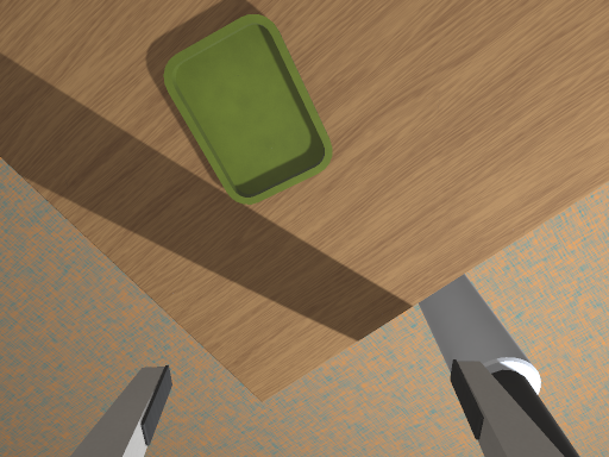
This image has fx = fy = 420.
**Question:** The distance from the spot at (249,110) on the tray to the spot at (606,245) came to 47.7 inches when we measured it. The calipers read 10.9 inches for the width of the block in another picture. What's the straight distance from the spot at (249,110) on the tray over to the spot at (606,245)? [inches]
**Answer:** 47.7

